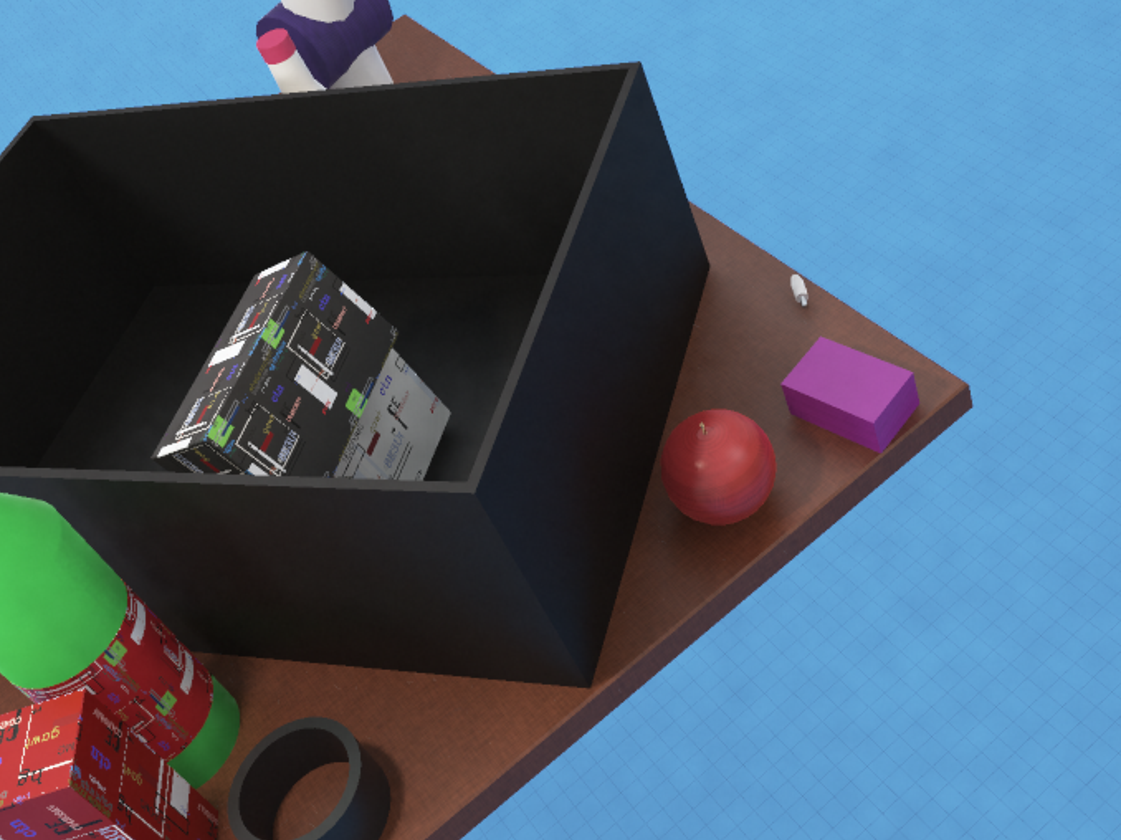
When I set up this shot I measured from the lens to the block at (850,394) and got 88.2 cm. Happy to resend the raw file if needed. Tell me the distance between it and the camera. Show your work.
Distance ~ 88.2 cm (from the question)
No estimate is needed, so the answer is 88.2 cm.
